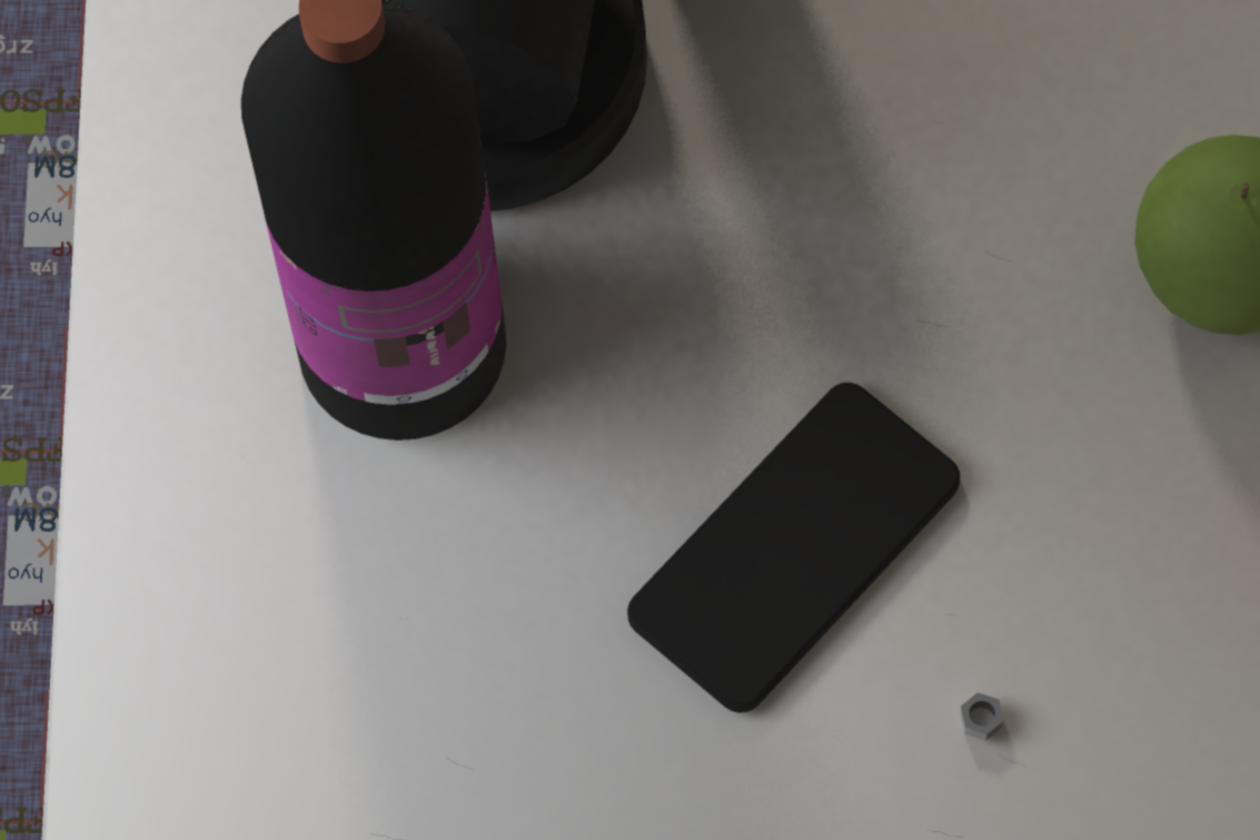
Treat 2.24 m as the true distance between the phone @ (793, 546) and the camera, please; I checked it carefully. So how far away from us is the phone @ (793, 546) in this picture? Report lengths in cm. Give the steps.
Distance from the camera = 224.0 cm (given)
Answer: 224.0 cm
